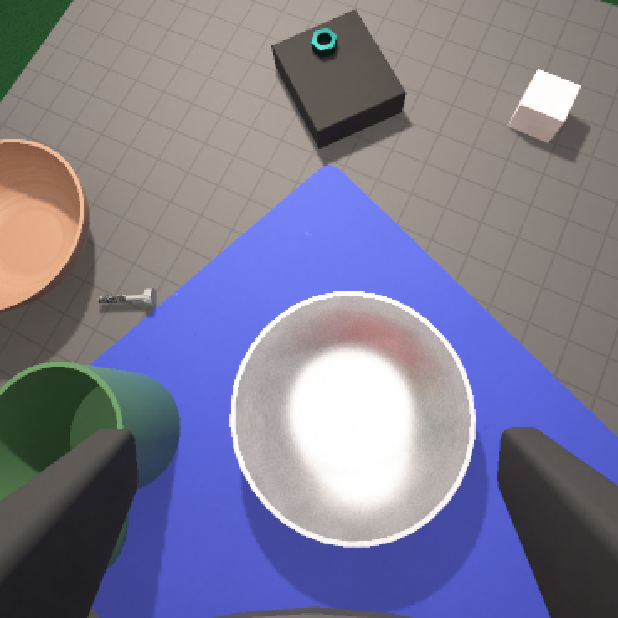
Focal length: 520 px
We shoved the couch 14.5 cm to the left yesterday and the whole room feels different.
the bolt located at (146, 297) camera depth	40.3 cm
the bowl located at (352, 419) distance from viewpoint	38.7 cm
